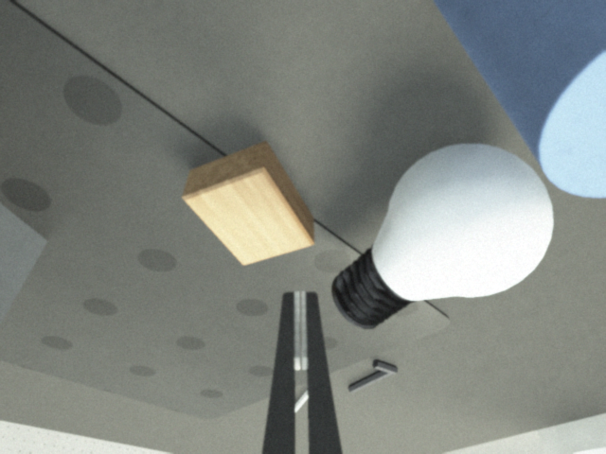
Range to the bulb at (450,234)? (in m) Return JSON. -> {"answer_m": 0.108}
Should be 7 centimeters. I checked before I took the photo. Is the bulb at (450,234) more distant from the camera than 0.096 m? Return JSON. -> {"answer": false}
